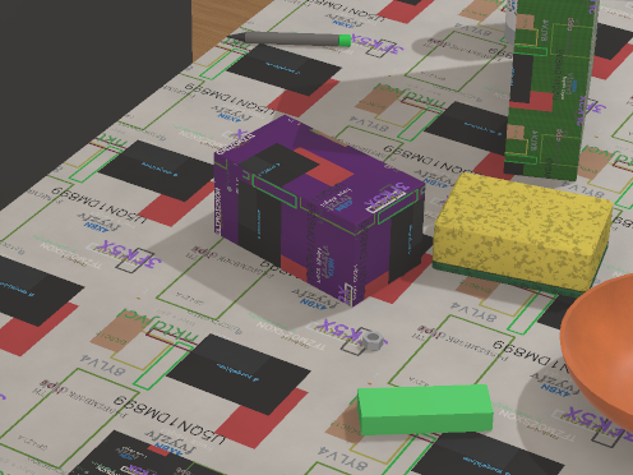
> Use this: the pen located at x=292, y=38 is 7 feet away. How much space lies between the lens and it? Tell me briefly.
Seen from the camera, the pen located at x=292, y=38 lies at a depth of 7 feet.
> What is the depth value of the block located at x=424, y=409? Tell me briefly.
The distance between the lens and the block located at x=424, y=409 is 5 feet.
